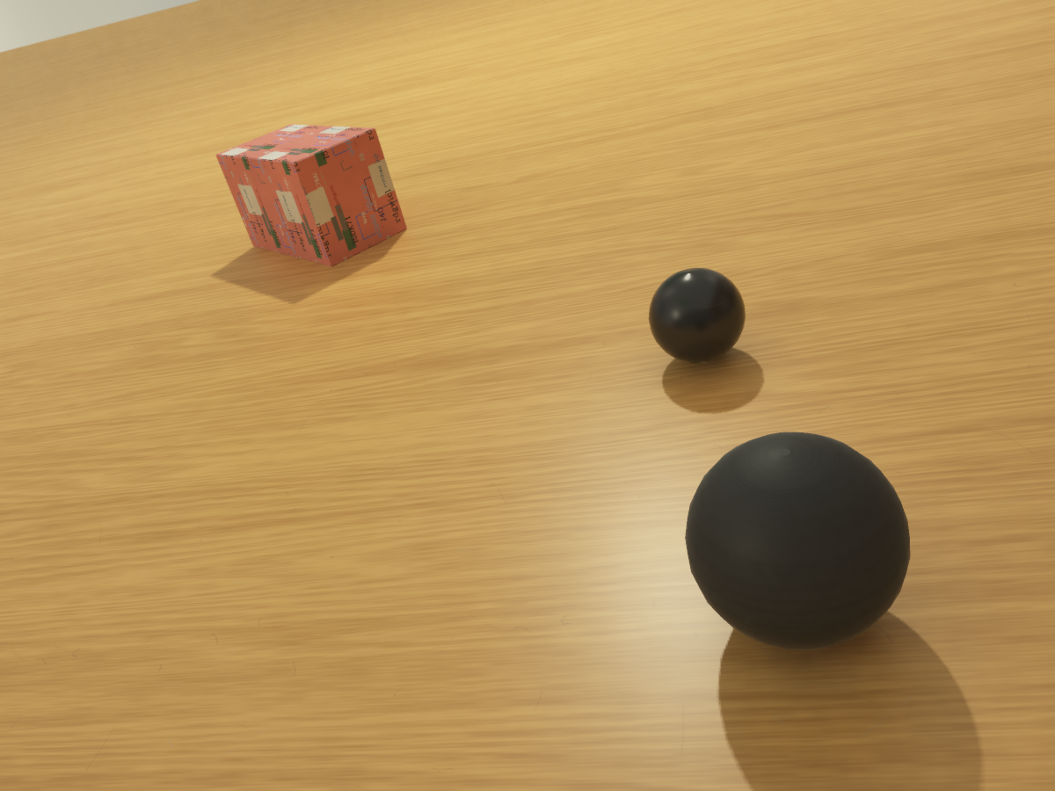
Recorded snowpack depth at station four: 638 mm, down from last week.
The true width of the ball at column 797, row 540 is 54 mm.
